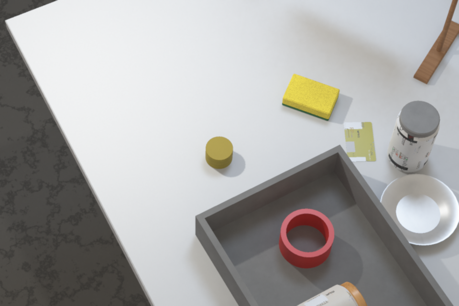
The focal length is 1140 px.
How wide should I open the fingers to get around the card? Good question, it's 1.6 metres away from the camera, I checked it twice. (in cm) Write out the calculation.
Distance from the camera = 160.0 cm (your figure)
Edge pixels: (345, 143), (373, 140)
Apparent size = √((373 - 345)² + (143 - 140)²) = 28 px
Real size = distance from the camera × apparent size / focal length = 160.0 × 28 / 1140 = 3.9 cm
